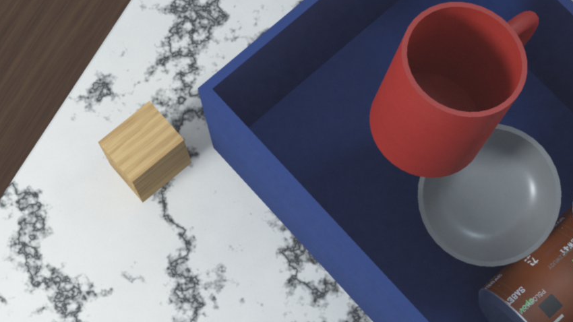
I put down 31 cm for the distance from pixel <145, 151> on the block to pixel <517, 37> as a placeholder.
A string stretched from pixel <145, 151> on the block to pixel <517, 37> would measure 25 cm.
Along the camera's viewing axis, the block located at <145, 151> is 83 cm out.
